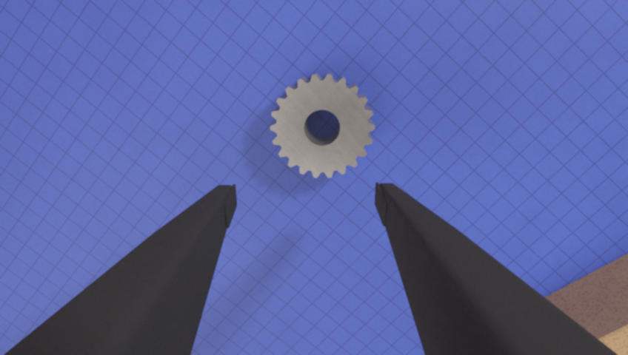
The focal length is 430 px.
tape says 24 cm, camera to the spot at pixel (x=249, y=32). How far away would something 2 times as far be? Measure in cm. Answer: 48 cm
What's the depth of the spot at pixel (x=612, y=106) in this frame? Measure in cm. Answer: ~24 cm
